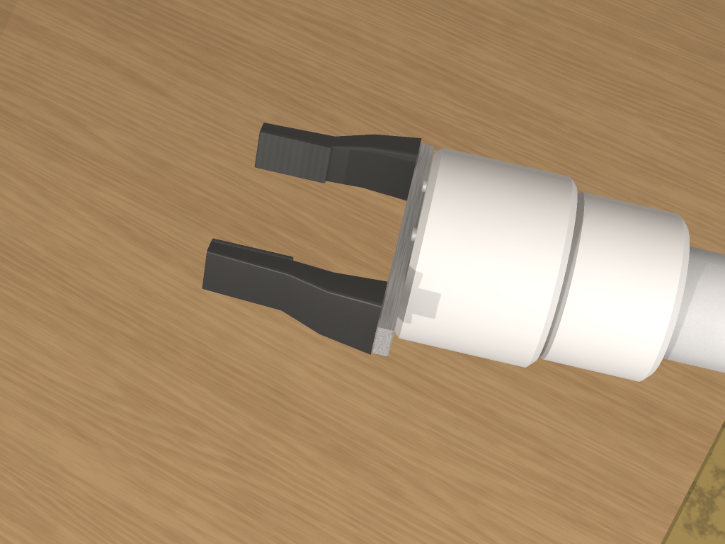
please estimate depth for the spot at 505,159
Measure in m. It's about 2 metres away.
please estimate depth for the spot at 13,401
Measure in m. Around 1.7 metres.
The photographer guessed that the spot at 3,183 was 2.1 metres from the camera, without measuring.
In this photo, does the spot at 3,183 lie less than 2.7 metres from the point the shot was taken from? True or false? true
